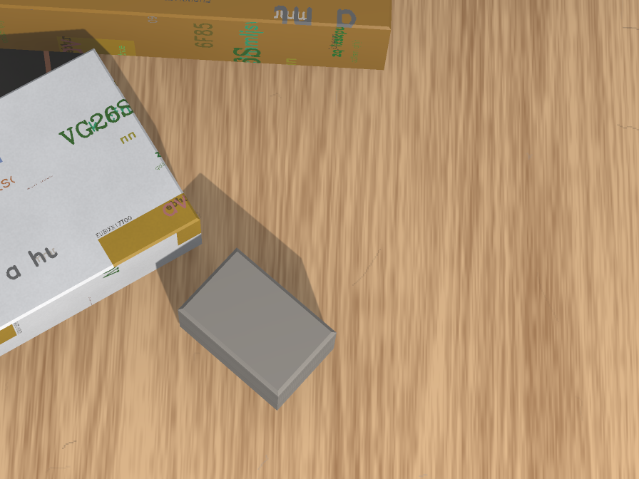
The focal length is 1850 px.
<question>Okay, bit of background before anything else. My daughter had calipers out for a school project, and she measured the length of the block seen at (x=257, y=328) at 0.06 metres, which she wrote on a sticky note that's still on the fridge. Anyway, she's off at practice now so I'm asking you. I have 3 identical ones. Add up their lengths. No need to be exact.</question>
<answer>0.18 metres</answer>
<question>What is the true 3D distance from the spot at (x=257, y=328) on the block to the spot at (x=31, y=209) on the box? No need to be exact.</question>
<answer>0.11 metres</answer>
